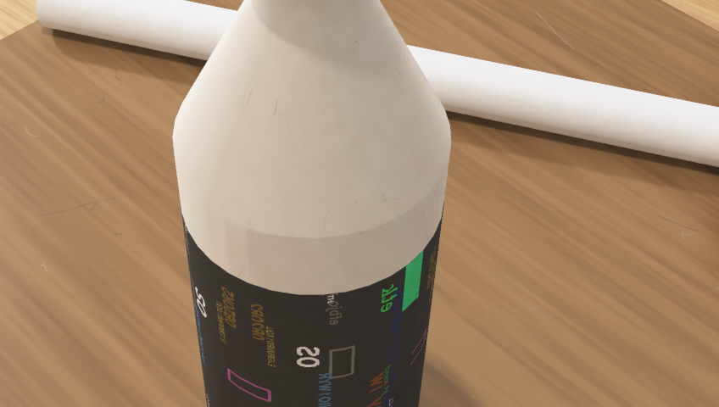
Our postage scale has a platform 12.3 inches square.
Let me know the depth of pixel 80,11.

About 20.6 inches

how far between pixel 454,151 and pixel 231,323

About 8.6 inches

